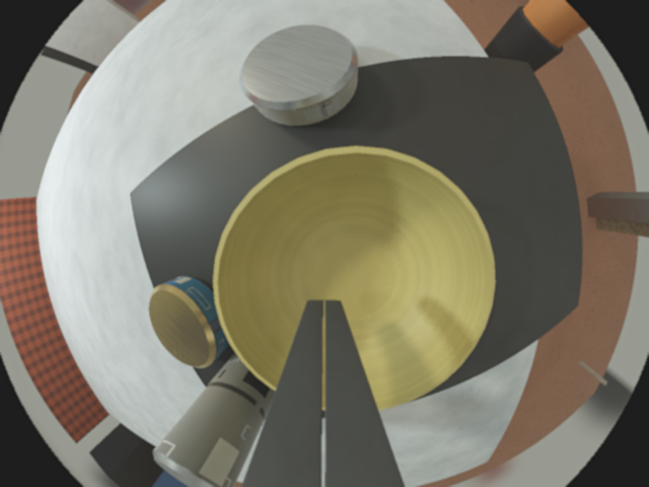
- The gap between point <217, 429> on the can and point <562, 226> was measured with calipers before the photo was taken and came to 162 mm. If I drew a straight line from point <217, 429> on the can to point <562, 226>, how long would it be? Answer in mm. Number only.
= 162
